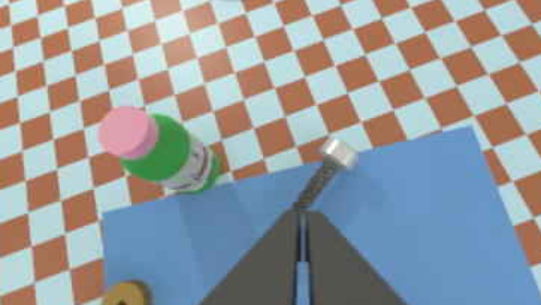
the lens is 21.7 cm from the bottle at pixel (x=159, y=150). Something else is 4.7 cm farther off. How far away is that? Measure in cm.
26.4 cm
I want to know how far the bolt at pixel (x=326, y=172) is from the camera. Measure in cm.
about 26.4 cm
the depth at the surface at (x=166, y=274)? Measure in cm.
about 28.8 cm
